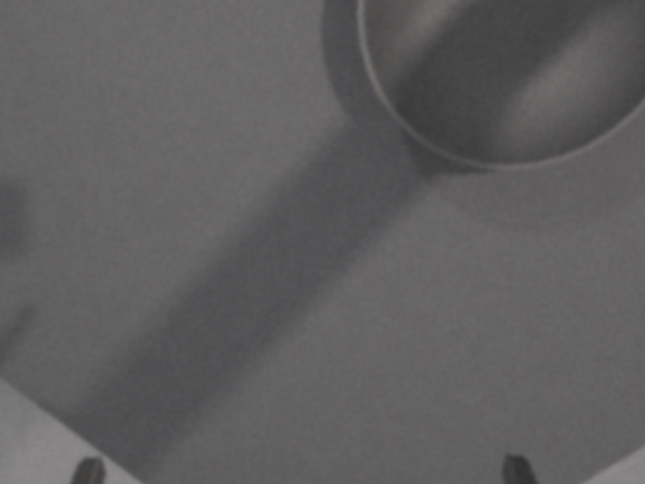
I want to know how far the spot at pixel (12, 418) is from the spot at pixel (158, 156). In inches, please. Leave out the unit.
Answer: 57.2
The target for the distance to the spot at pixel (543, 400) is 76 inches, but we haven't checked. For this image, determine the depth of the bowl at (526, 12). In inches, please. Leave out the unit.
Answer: 15.1
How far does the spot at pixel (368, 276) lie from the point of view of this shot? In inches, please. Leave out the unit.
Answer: 18.1
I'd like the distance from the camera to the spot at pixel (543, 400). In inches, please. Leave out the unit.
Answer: 19.4
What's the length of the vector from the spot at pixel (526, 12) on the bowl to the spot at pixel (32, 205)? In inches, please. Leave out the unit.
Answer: 13.1
